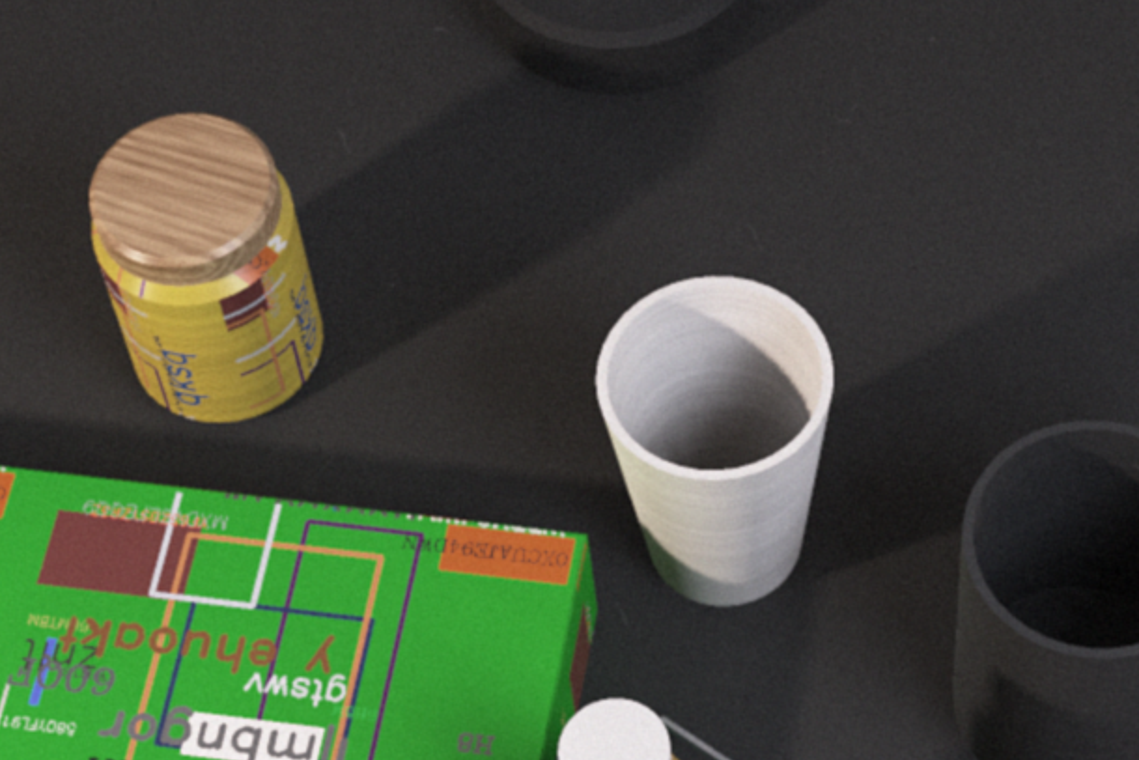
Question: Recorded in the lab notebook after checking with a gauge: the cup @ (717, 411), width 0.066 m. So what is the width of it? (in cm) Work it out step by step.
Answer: Physical size ≈ 6.6 cm, as given
There's nothing to calculate: the width is 6.6 cm.
